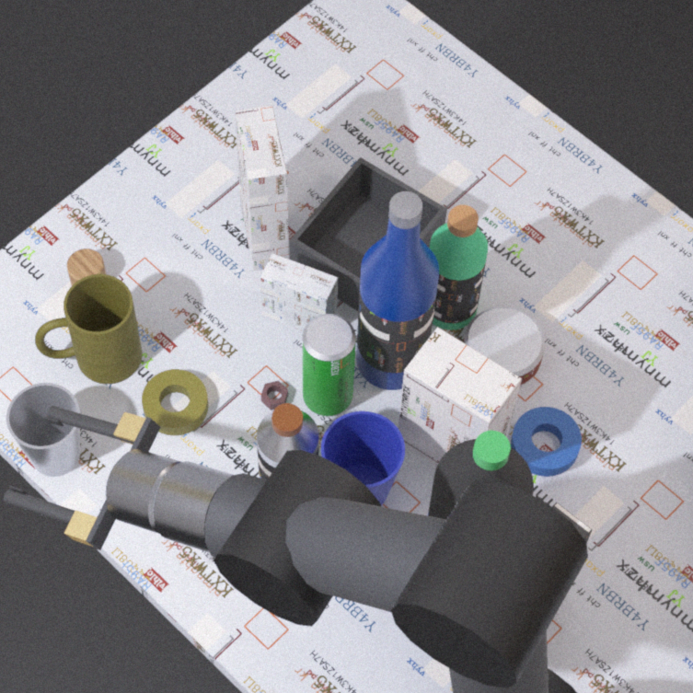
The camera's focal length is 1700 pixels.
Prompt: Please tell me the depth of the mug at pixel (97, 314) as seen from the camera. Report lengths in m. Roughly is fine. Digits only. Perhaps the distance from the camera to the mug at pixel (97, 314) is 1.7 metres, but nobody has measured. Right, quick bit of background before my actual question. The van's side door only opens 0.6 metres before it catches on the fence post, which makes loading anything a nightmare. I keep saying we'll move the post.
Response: 1.8

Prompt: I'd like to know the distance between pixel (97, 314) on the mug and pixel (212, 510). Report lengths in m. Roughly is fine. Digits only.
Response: 0.4

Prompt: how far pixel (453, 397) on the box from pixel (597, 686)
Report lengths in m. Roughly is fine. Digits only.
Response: 0.3

